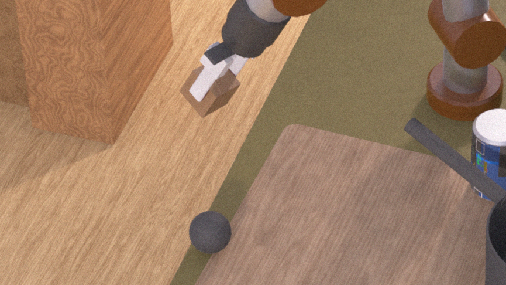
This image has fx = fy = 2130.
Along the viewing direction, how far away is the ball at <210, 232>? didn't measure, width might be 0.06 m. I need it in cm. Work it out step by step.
Real size ≈ 5.5 cm
Opposite edges: (191, 241), (228, 222)
Size in pixels = √((228 − 191)² + (241 − 222)²) = 42 px
Depth = focal length × real size ÷ size in pixels = 2130 × 5.5 ÷ 42 = 278.9 cm
